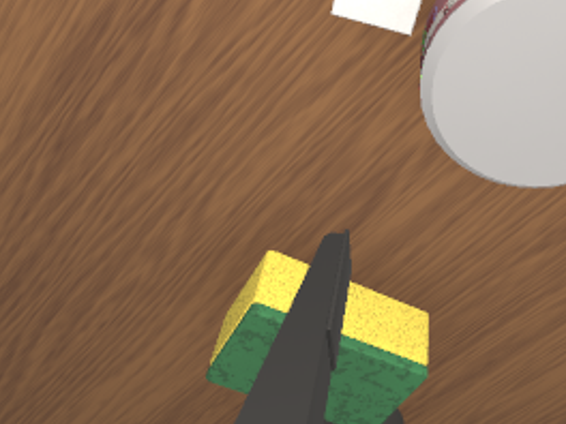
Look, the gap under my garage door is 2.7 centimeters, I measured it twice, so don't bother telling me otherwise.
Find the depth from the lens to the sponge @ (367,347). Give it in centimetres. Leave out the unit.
30
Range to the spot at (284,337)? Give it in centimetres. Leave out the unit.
10.1
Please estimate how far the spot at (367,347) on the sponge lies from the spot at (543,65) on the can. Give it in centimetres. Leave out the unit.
15.7
